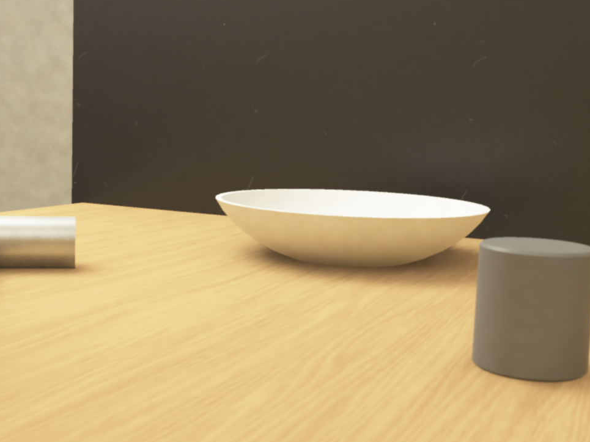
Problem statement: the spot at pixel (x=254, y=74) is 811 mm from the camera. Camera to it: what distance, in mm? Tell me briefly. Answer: No need to estimate: it's 811 mm.
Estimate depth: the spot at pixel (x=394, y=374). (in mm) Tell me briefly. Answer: The camera is 336 mm from the spot at pixel (x=394, y=374).
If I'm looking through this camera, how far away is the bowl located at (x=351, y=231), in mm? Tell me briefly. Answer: 530 mm from the camera.
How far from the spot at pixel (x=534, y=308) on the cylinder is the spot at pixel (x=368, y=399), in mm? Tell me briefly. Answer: 74 mm
